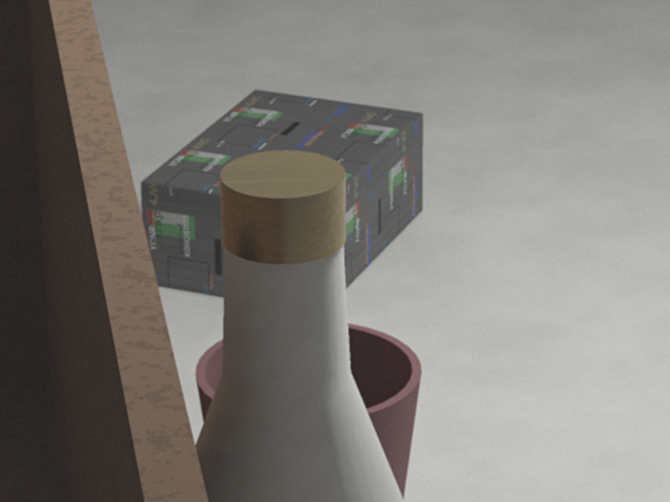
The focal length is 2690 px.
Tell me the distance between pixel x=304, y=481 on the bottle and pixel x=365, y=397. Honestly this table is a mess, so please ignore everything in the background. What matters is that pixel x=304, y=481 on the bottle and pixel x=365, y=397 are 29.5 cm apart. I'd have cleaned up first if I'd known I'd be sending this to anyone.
29.5 cm
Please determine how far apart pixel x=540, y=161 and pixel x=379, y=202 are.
16.4 cm
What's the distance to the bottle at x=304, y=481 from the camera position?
80.5 cm
